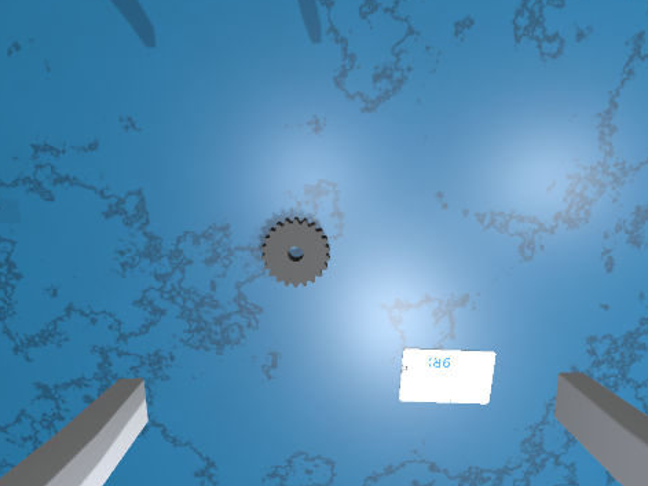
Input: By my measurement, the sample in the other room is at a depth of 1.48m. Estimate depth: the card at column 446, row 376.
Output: Around 0.428m
